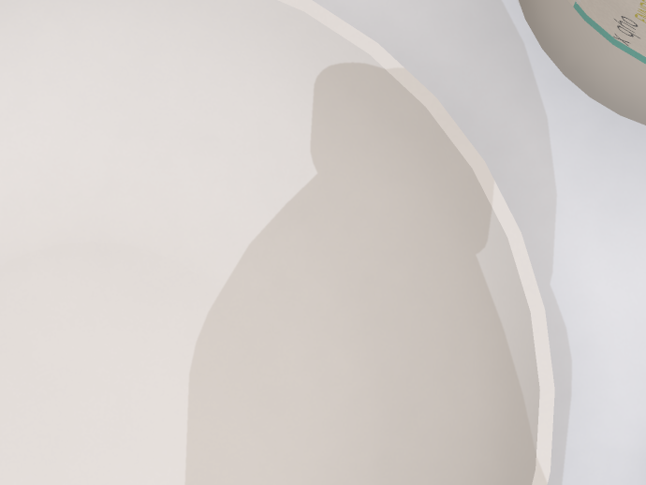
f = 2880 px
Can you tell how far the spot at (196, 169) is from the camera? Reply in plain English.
Roughly 622 mm.
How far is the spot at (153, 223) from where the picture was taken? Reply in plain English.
Depth: 624 mm.
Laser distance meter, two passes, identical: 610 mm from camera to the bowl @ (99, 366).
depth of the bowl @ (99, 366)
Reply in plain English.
610 mm from the camera.
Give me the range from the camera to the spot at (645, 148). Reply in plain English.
The depth is 630 mm.
